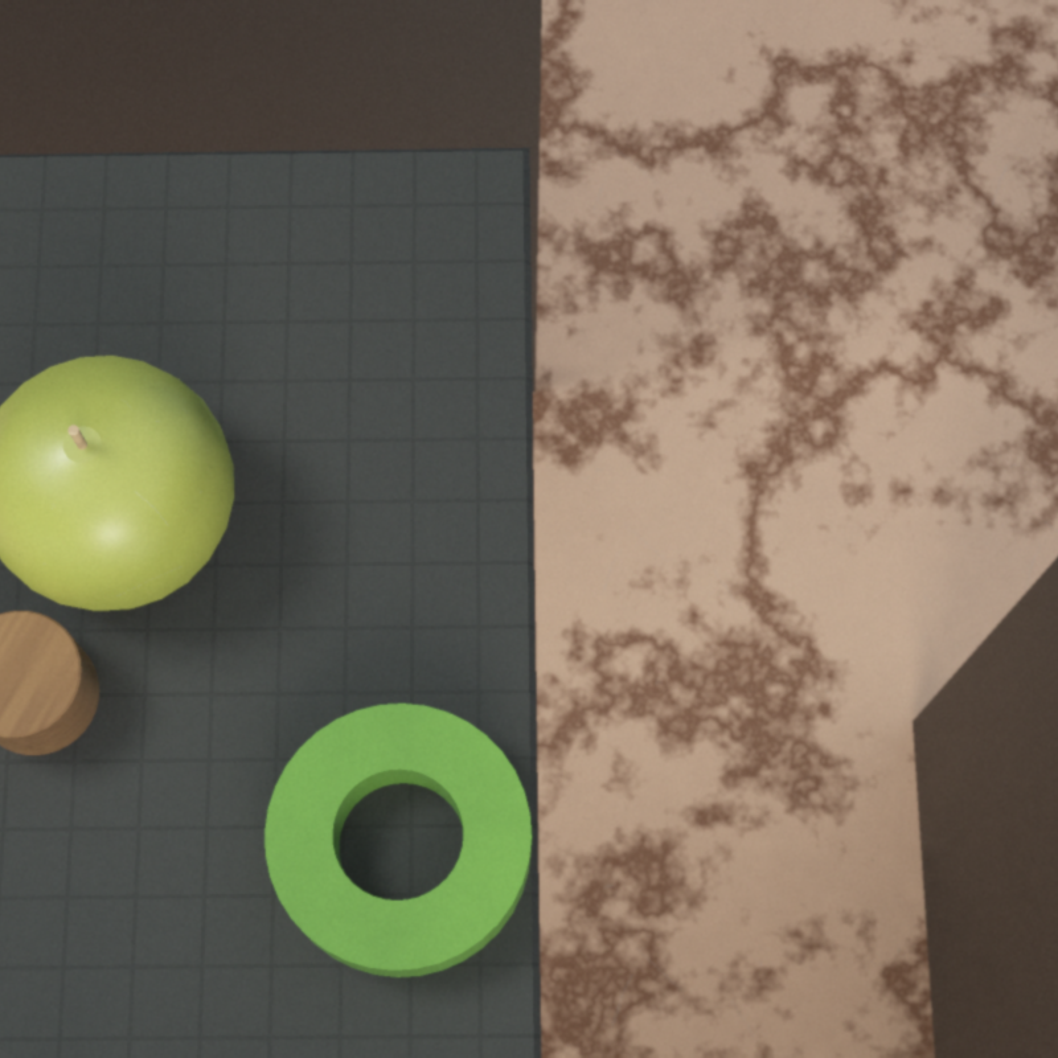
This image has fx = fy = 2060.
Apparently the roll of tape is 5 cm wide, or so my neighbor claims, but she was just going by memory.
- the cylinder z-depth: 51 cm.
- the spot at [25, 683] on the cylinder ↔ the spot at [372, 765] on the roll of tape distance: 9 cm.
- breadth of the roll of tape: 7 cm.
